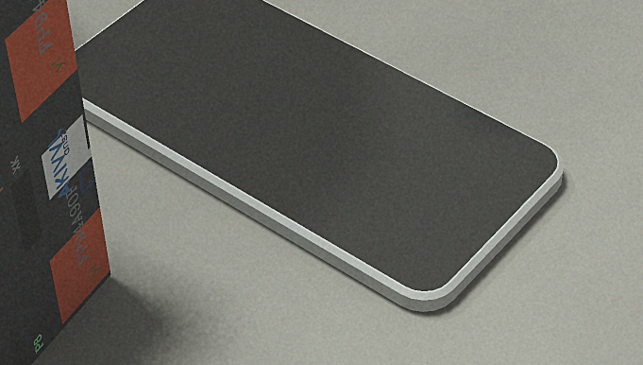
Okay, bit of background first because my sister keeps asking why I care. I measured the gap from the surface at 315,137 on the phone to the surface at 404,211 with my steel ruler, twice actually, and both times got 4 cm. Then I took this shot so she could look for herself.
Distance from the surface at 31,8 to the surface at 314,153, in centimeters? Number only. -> 12.8
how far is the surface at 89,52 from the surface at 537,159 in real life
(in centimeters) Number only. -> 14.7
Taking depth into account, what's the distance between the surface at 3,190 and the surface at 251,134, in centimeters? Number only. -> 11.1
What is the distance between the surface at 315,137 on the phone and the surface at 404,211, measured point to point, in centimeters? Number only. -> 4
